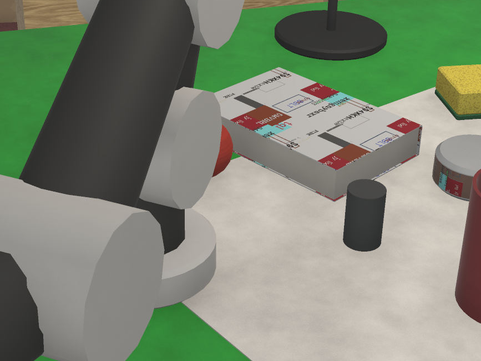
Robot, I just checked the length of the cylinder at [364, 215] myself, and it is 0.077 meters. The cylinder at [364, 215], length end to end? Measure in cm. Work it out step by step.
True size ≈ 7.7 cm, as given
So the length is 7.7 cm.
